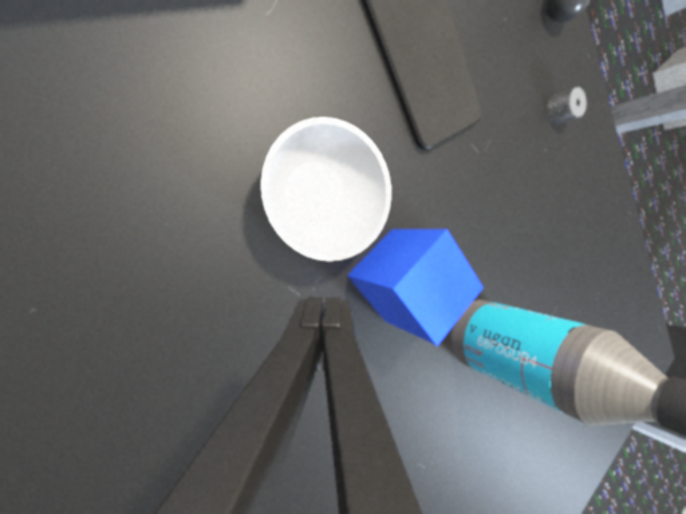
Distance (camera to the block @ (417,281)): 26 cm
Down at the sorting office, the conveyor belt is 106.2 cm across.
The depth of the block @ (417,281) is 26 cm.
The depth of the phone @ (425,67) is 33.1 cm.
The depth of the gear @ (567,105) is 41.5 cm.
